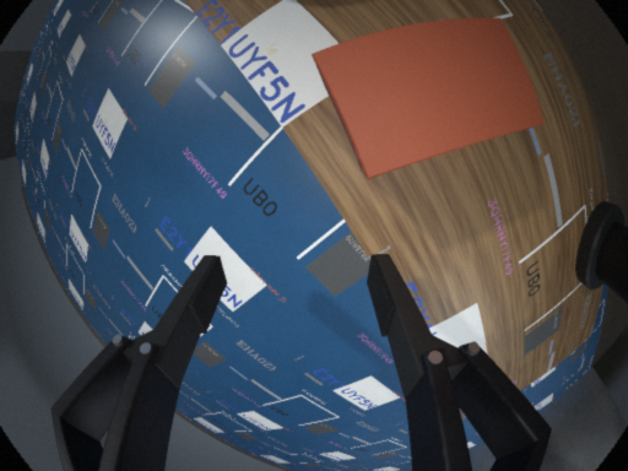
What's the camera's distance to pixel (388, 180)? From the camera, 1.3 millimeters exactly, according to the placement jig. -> That 1.3 millimeters doesn't fit this picture. I'd estimate 126 millimeters.
